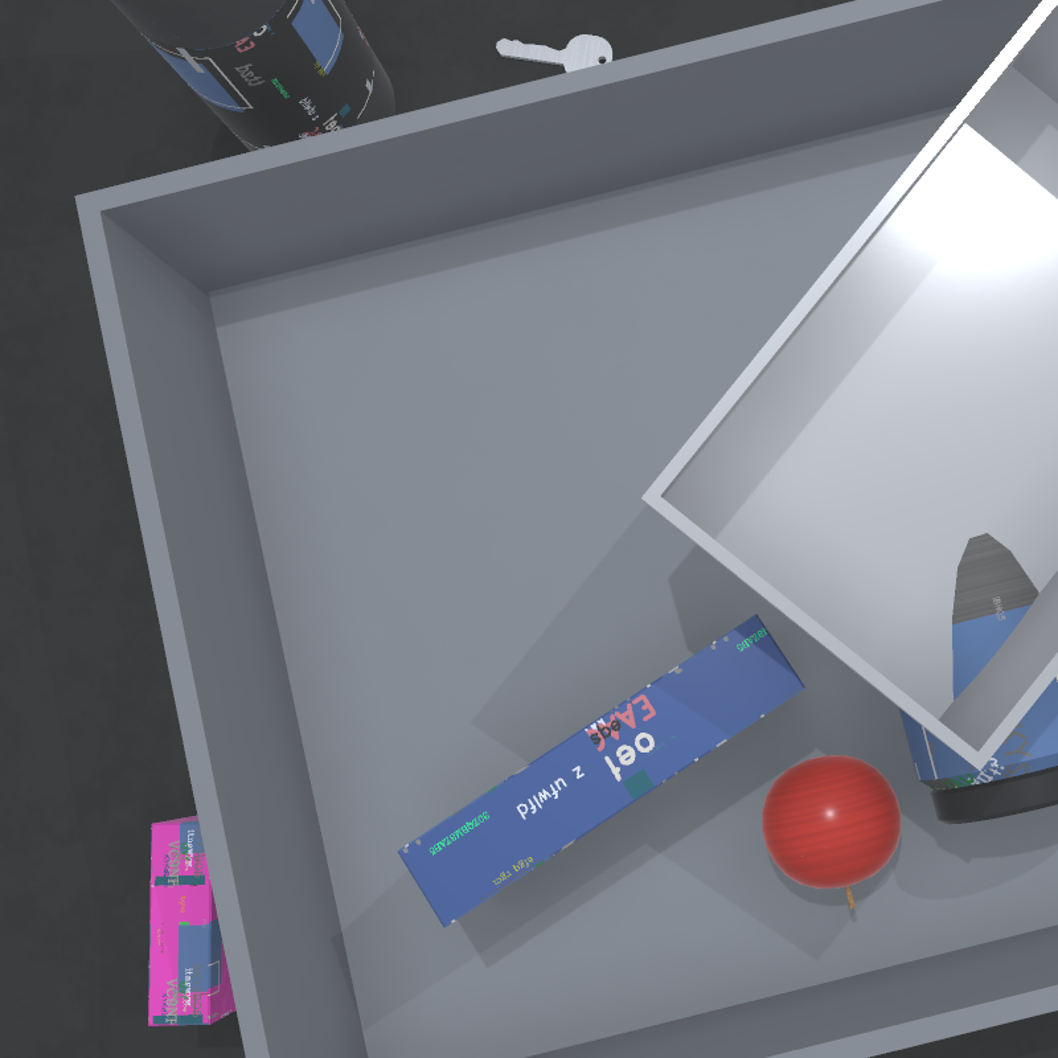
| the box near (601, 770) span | 0.169 m. |
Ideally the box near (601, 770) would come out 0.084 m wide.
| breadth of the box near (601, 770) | 0.035 m. |
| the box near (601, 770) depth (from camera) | 0.586 m. |
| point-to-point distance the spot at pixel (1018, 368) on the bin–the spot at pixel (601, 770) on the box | 0.233 m. |
